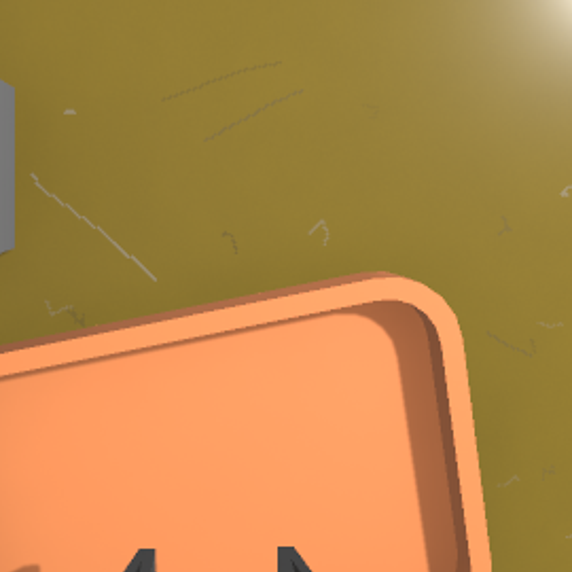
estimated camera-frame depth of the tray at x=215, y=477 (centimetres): 18.3
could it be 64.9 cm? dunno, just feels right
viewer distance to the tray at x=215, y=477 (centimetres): 18.3
